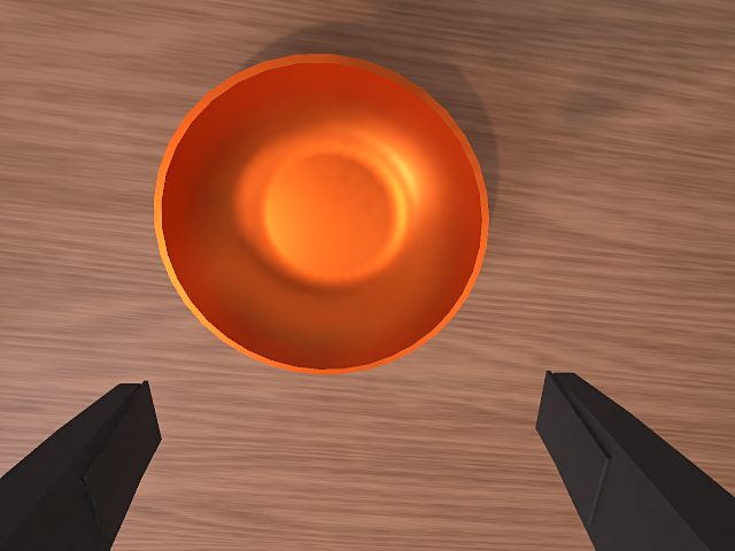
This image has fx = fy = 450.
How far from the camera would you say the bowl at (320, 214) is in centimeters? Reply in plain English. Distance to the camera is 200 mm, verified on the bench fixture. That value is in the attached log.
The bowl at (320, 214) has a depth from the camera of 20 centimetres.

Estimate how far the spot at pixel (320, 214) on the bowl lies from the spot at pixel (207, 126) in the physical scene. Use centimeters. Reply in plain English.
A straight line from the spot at pixel (320, 214) on the bowl to the spot at pixel (207, 126) would be 5.9 centimetres long.

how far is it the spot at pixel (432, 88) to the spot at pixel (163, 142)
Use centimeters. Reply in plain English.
The direct distance between the spot at pixel (432, 88) and the spot at pixel (163, 142) works out to 11.5 centimetres.

